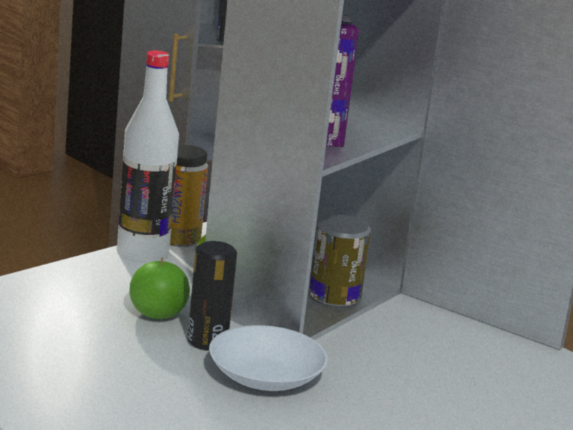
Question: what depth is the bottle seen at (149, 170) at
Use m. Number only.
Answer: 2.06

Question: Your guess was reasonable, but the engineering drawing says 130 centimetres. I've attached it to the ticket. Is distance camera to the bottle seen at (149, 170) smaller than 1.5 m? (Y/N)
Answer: Y

